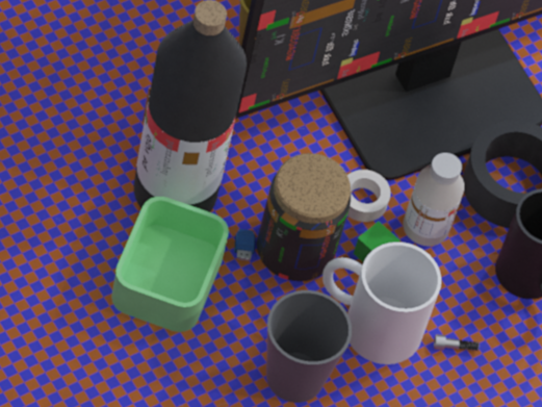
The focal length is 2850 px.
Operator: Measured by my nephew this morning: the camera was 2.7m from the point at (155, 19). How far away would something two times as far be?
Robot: That would be 5.4m.
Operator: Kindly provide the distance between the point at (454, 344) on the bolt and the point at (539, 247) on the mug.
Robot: Straight line: 0.12m.
